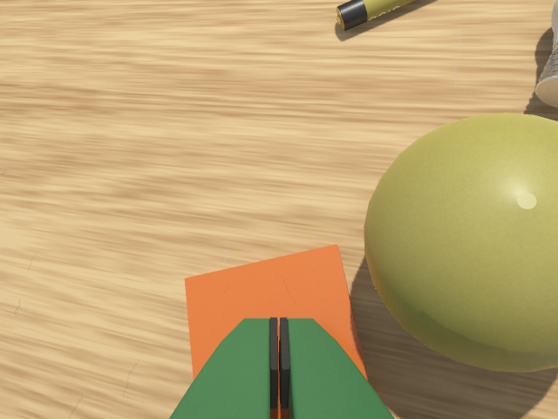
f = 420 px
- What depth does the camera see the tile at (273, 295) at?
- Approx. 0.151 m.
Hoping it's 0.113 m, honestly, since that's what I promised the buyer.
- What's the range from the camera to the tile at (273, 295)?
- Approx. 0.151 m.
